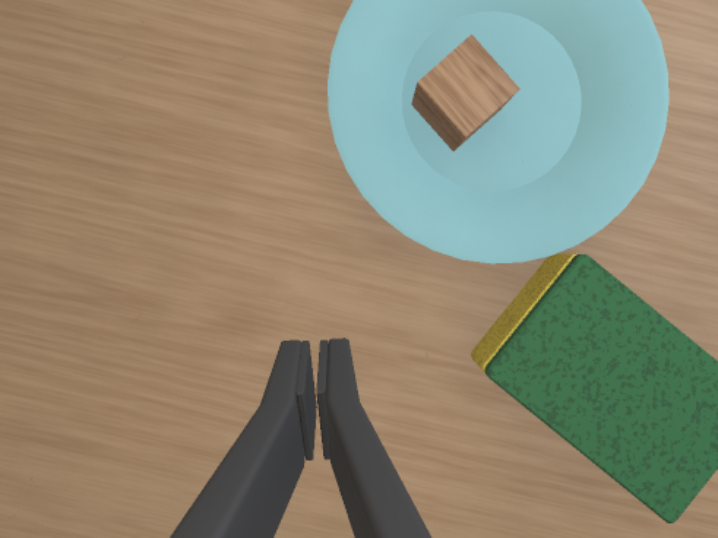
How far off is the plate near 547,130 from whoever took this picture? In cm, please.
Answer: 20.5 centimeters.
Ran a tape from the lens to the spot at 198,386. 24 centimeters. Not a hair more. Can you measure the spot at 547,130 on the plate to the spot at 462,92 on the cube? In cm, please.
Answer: 5.8 centimeters.
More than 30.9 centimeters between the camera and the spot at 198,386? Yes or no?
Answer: No.
